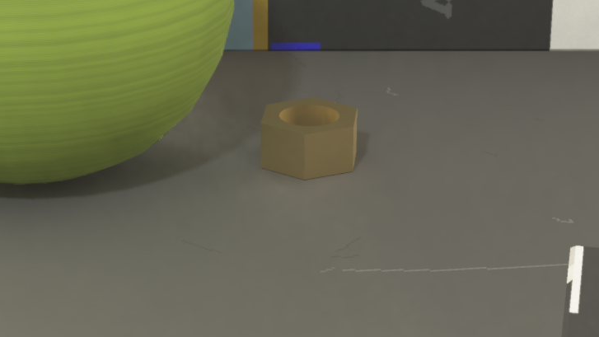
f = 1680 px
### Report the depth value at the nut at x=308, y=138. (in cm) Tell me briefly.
In camera coordinates, the nut at x=308, y=138 has a depth of 34.1cm.

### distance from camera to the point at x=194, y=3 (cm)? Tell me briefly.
Relative to the camera, the point at x=194, y=3 sits at a depth of 31.7cm.

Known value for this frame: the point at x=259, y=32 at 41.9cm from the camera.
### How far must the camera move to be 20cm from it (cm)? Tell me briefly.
It works out to 21.9cm.

